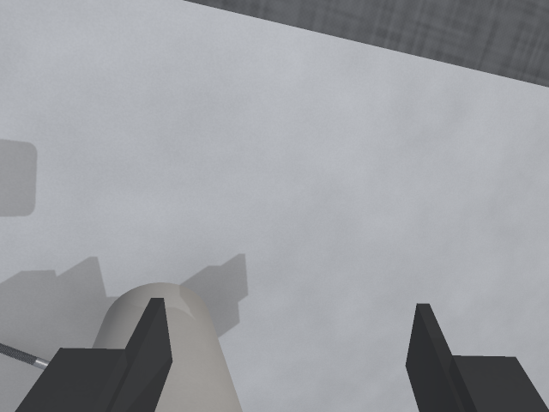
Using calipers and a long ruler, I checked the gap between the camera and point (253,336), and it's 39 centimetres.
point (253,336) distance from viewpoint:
39 centimetres
